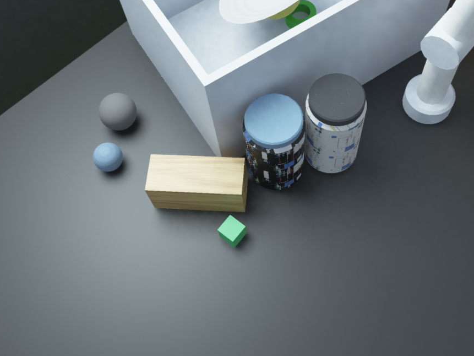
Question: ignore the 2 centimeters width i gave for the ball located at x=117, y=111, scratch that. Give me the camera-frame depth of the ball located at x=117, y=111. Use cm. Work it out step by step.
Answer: Physical size ≈ 5.4 cm
Edge pixels: (104, 98), (130, 124)
Size in pixels = sqrt((130 - 104)^2 + (124 - 98)^2) = 37 px
Focal length ≈ 590 px
Distance = focal length * physical size / size in pixels = 590 * 5.4 / 37 = 86.1 cm
